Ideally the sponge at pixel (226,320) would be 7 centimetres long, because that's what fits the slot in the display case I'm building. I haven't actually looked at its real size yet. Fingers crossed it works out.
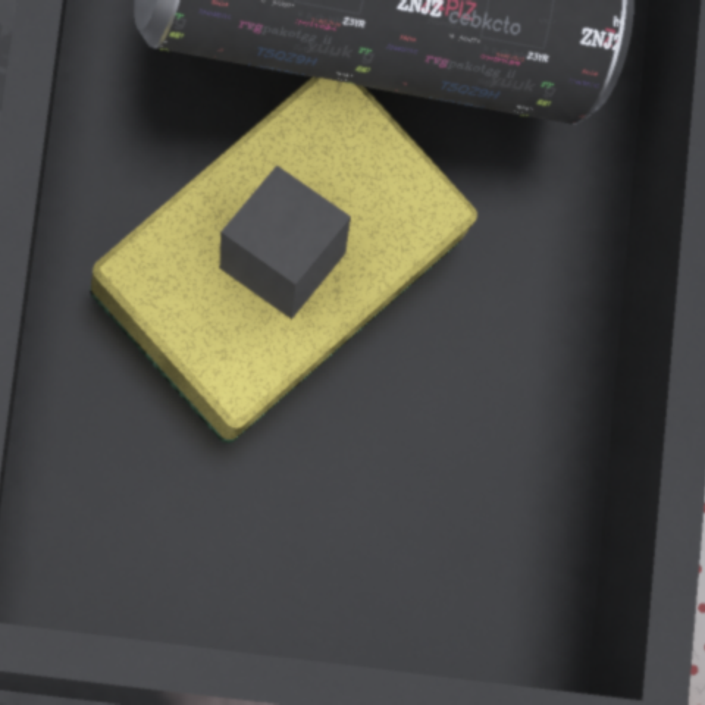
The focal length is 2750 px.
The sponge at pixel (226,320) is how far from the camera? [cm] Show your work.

True size ≈ 9.8 cm
Endpoints: (152, 363), (409, 137)
Size in the image = √((409 − 152)² + (363 − 137)²) = 342 px
Distance = focal length × true size ÷ size in the image = 2750 × 9.8 ÷ 342 = 78.8 cm
